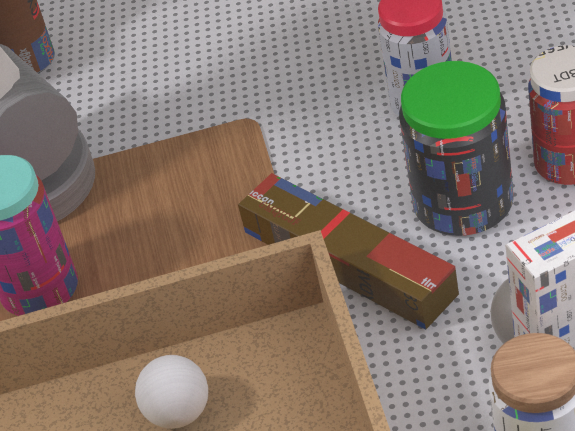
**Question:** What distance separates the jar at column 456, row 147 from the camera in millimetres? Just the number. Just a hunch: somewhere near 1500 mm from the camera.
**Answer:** 1310

